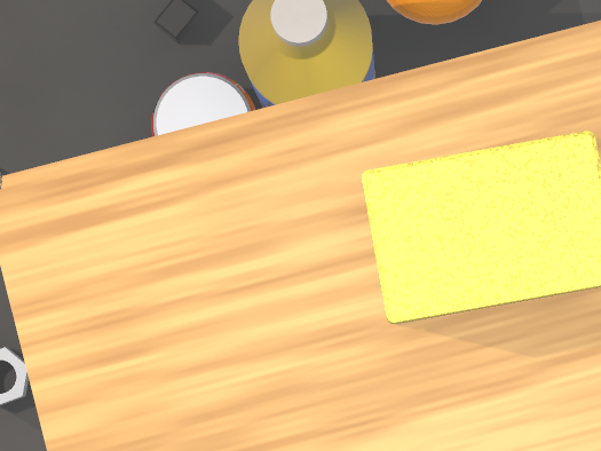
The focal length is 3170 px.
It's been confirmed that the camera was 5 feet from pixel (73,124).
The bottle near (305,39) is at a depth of 4 feet.
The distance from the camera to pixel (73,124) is 5 feet.
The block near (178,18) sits 5 feet from the camera.
